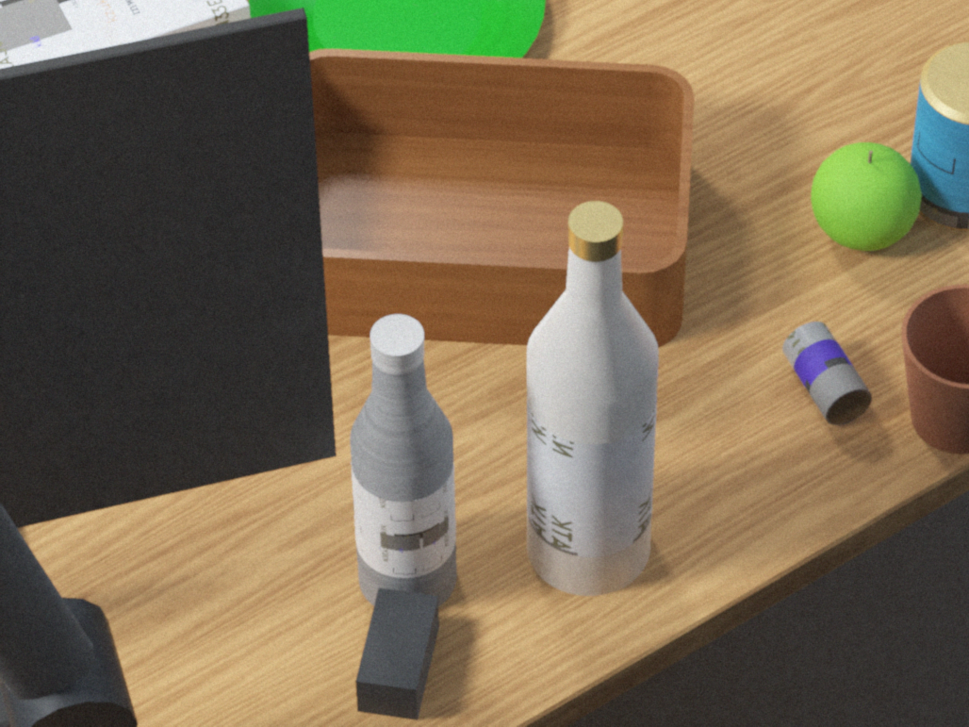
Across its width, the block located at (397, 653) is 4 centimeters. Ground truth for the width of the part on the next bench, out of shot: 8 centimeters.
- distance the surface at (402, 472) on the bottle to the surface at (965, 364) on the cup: 41 centimeters
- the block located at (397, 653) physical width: 4 centimeters
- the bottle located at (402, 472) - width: 6 centimeters
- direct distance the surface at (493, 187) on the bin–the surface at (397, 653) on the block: 40 centimeters
